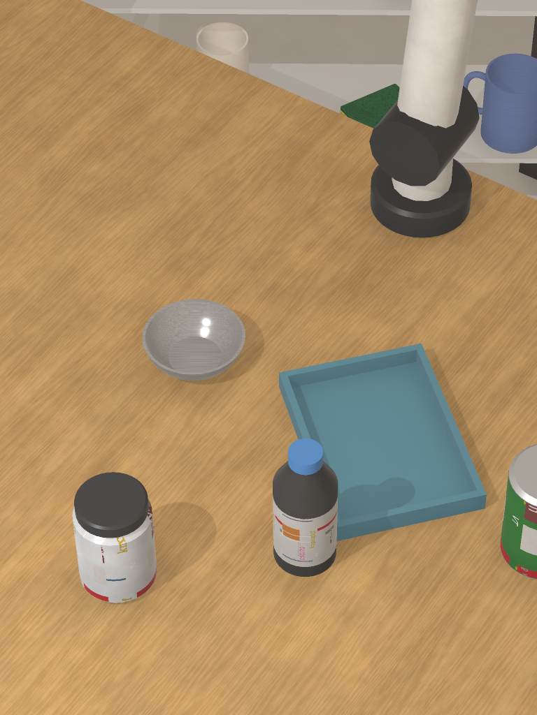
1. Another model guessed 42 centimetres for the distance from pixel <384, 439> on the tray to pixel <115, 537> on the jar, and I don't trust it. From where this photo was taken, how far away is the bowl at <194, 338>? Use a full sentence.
Measured from the camera, the bowl at <194, 338> is 210 centimetres away.
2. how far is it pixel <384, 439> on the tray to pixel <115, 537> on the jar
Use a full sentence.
The Euclidean distance from pixel <384, 439> on the tray to pixel <115, 537> on the jar measures 32 centimetres.
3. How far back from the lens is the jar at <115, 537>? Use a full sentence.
The camera depth at the jar at <115, 537> is 182 centimetres.
